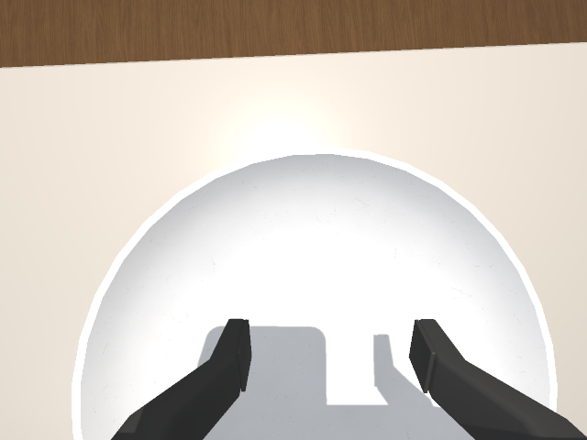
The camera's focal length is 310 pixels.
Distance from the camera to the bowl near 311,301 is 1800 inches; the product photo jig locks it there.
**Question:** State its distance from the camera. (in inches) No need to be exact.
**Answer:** It looks closer to 6 inches, so I'd double-check that 1800 inches.

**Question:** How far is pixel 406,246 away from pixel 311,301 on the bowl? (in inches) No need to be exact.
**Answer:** 2 inches

